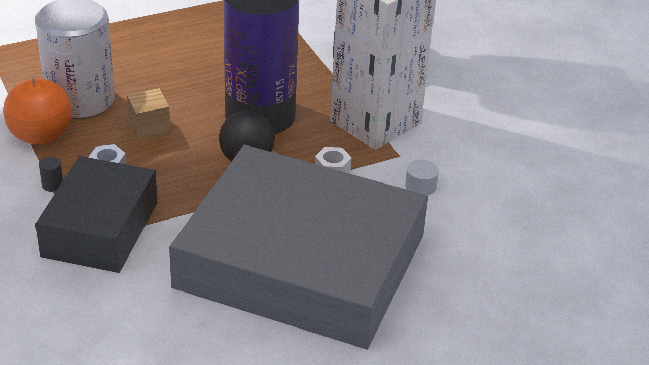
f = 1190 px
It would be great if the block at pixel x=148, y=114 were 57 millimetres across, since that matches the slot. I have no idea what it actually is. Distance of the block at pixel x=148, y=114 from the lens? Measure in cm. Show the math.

Actual size ≈ 4.4 cm
Edges: (128, 118), (169, 110)
Size in the image = sqrt((169 - 128)^2 + (118 - 110)^2) = 42 px
Distance from the camera = focal length * actual size / size in the image = 1190 * 4.4 / 42 = 124.7 cm
